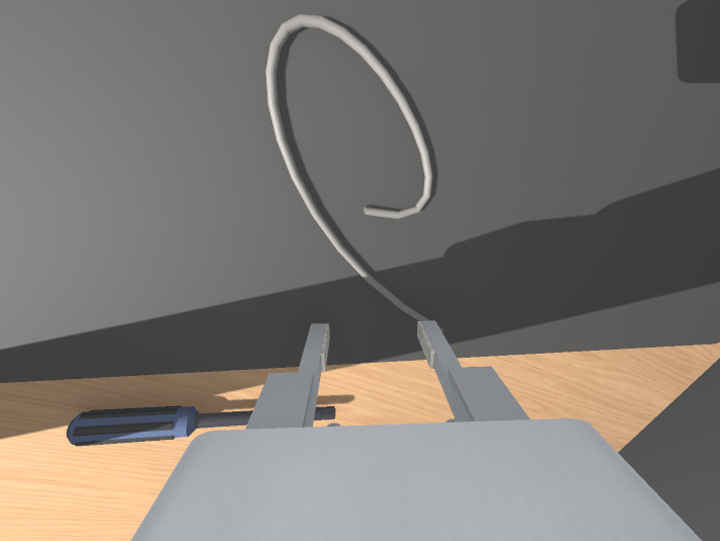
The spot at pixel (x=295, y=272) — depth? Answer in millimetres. approximately 163 millimeters
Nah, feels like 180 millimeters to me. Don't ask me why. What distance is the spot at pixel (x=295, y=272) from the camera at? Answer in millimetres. approximately 163 millimeters
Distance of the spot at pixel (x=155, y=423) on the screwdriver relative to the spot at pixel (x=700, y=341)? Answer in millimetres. approximately 426 millimeters
